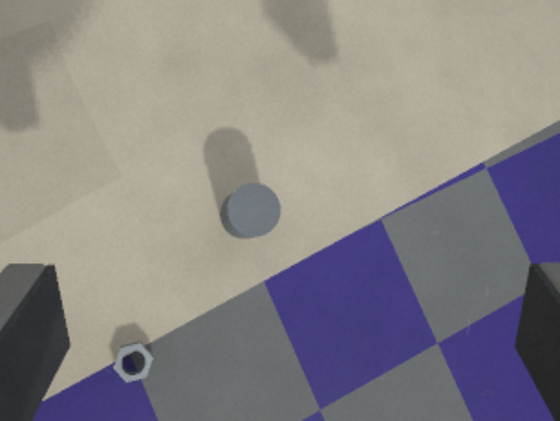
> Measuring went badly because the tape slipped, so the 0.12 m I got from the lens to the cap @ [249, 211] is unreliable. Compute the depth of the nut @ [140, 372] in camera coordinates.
0.163 m
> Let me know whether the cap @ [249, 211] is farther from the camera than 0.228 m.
no
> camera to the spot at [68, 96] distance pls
0.169 m
